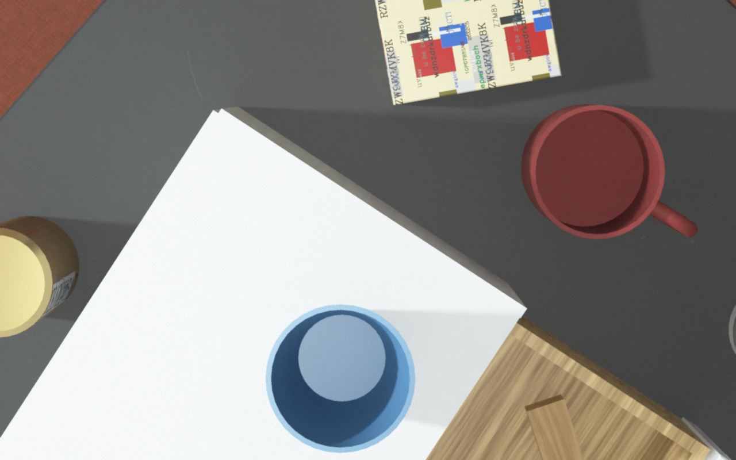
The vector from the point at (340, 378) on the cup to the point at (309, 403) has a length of 1.3 inches.
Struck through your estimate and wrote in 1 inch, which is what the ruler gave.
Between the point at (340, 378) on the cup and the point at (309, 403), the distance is 1 inch.
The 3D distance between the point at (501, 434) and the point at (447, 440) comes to 1.1 inches.
